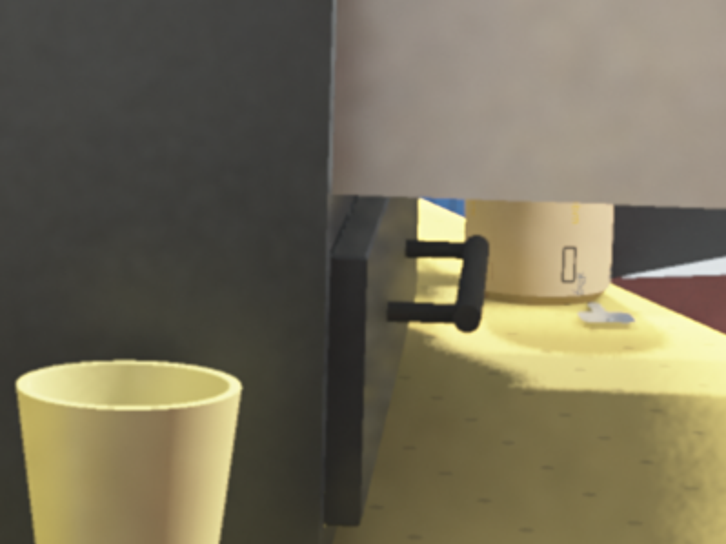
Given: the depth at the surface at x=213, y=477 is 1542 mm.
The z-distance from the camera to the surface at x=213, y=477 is 1542 mm.
